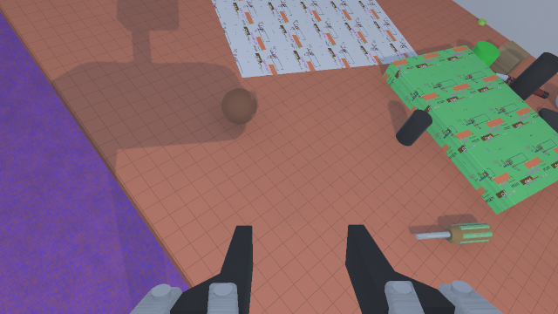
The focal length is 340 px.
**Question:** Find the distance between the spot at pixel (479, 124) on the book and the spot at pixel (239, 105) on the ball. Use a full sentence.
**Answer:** The segment joining the spot at pixel (479, 124) on the book and the spot at pixel (239, 105) on the ball has a length of 30.9 centimeters.

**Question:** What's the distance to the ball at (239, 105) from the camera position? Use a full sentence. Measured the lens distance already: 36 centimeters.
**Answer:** Seen from the camera, the ball at (239, 105) lies at a depth of 36 centimeters.

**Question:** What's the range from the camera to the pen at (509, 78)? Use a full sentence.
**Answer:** The distance between the lens and the pen at (509, 78) is 54.6 centimeters.

